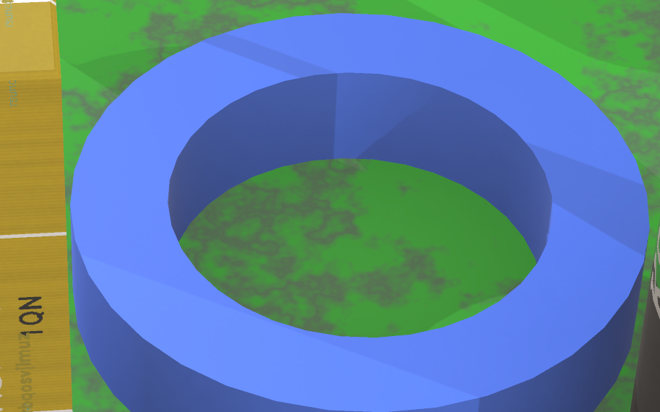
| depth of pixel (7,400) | 0.435 m |
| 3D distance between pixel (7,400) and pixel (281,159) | 0.211 m |
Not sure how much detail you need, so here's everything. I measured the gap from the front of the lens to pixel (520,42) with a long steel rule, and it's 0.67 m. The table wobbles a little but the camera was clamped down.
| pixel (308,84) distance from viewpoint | 0.624 m |
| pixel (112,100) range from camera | 0.651 m |
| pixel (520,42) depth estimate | 0.67 m |
